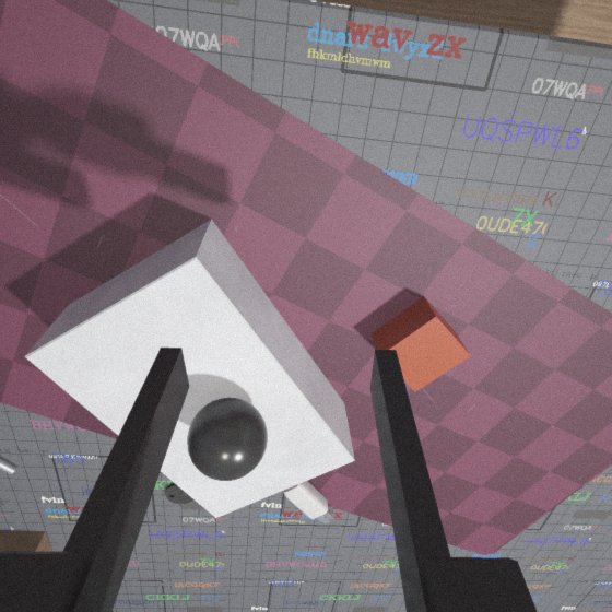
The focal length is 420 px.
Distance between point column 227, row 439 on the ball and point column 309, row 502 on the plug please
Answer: 0.171 m
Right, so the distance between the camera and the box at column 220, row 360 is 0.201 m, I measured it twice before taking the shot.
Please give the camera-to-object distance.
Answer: 0.201 m
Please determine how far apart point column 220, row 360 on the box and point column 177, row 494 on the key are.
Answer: 0.178 m
